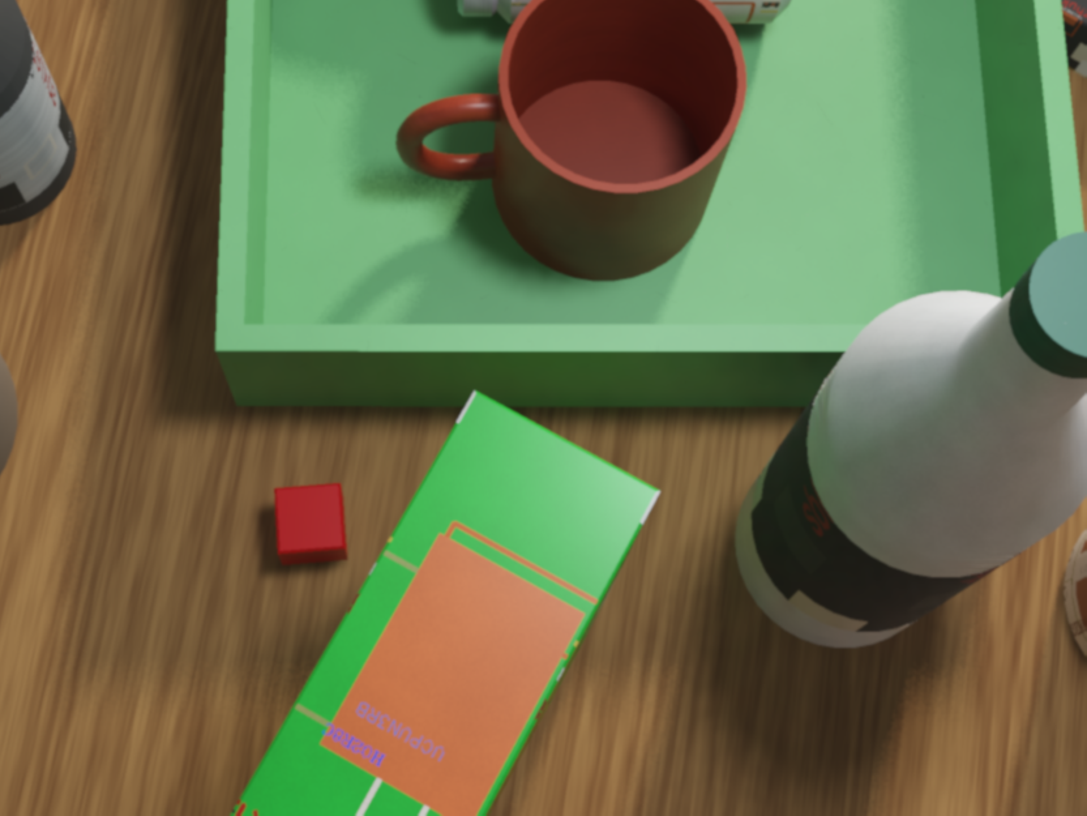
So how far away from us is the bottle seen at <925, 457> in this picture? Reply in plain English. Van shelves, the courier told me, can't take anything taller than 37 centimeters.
Seen from the camera, the bottle seen at <925, 457> lies at a depth of 52.2 centimeters.
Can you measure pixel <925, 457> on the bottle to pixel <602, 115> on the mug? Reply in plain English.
As the crow flies, pixel <925, 457> on the bottle to pixel <602, 115> on the mug is 28.5 centimeters.
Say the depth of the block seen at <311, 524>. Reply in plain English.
The distance from the camera to the block seen at <311, 524> is 71.1 centimeters.
